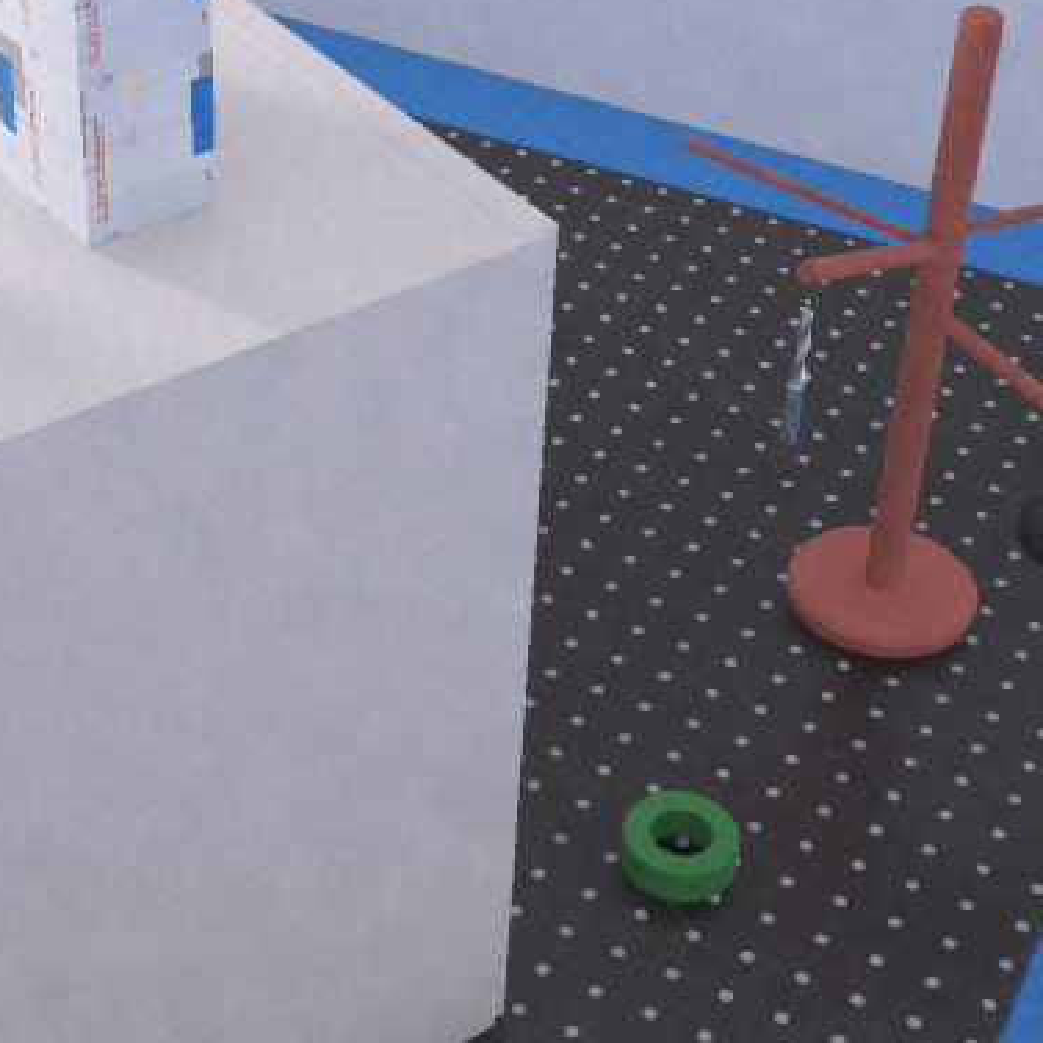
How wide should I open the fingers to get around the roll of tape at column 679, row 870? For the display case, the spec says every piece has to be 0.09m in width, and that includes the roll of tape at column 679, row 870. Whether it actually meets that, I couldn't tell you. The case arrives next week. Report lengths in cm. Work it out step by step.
Distance from the camera ≈ 126.1 cm
Edge pixels: (623, 846), (737, 846)
Size in pixels = 737 − 623 = 114 px
Focal length ≈ 2510 px
Physical size = distance from the camera × size in pixels ÷ focal length = 126.1 × 114 ÷ 2510 = 5.7 cm
